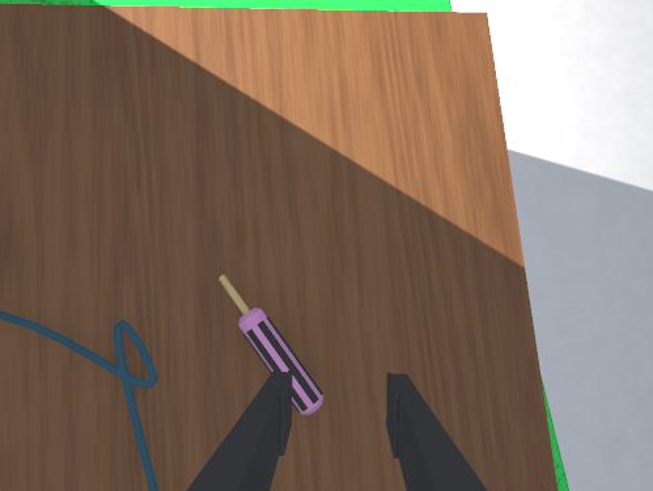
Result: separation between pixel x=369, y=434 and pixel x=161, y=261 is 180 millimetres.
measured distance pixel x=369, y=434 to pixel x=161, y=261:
180 millimetres.
